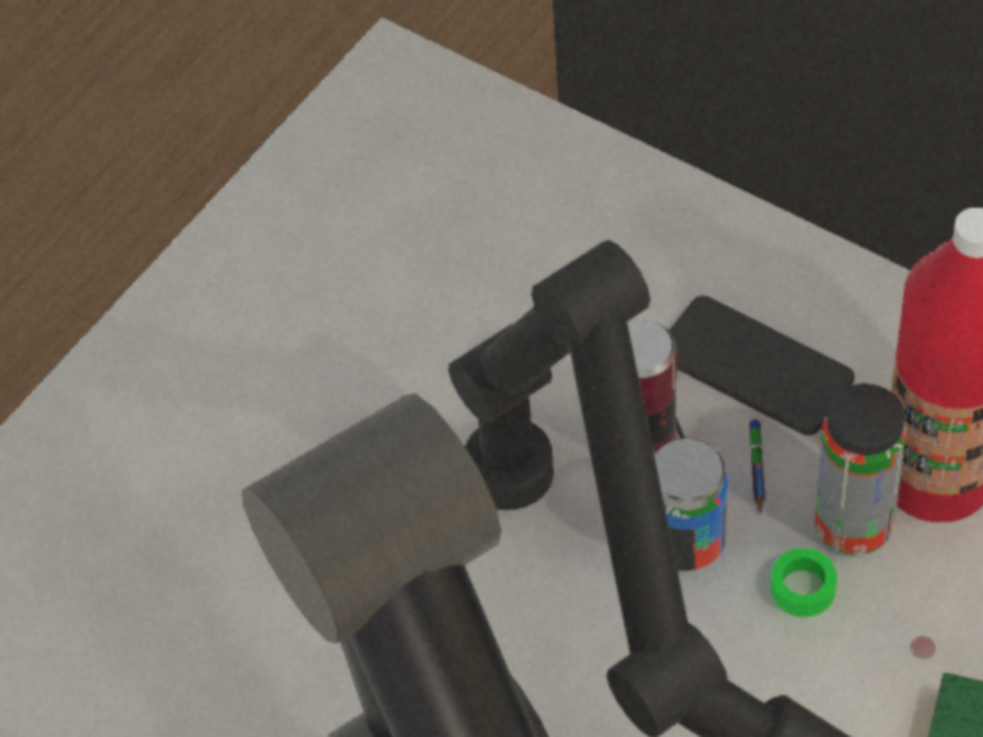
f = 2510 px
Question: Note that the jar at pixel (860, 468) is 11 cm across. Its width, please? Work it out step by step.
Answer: Physical span ~ 11.0 cm (given)
So the width is 11.0 cm.
